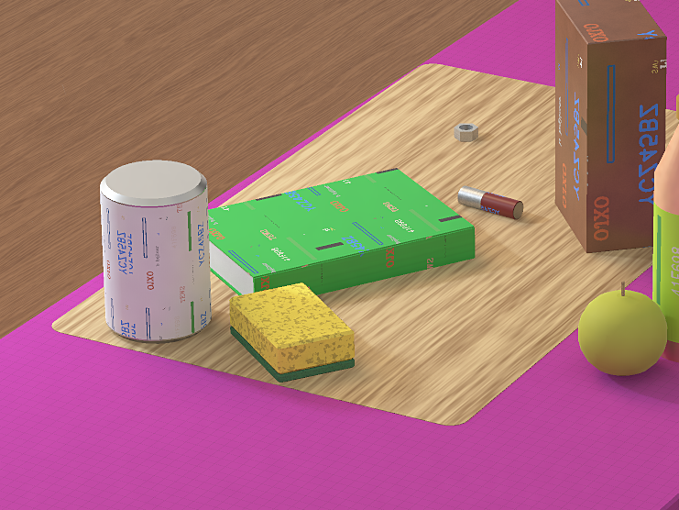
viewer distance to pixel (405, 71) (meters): 5.48
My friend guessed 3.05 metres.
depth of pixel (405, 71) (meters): 5.48
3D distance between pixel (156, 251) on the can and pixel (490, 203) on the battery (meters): 0.32
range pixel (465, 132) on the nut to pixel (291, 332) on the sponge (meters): 0.41
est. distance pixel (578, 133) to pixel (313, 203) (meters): 0.2
